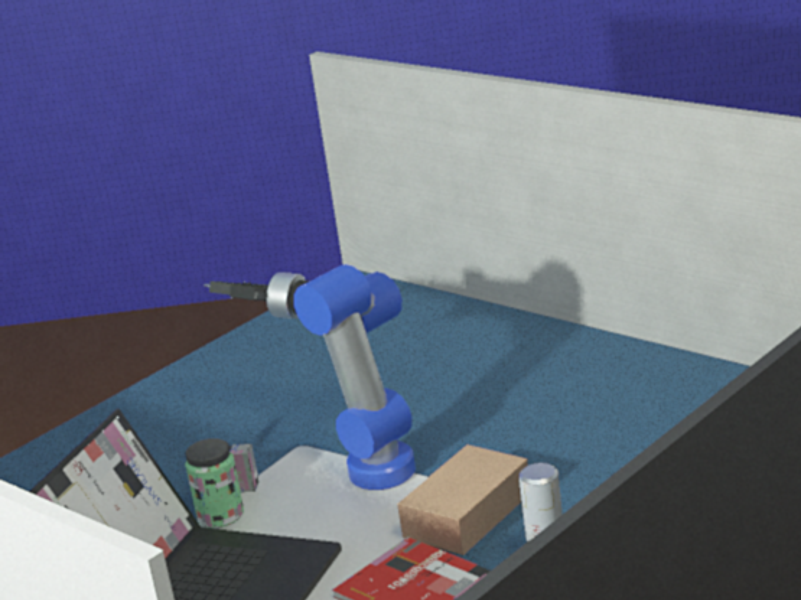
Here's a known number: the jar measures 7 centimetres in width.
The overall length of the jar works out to 13 centimetres.
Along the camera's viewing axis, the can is 227 centimetres out.
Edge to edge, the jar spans 7 centimetres.
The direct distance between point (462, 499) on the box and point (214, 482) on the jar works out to 38 centimetres.
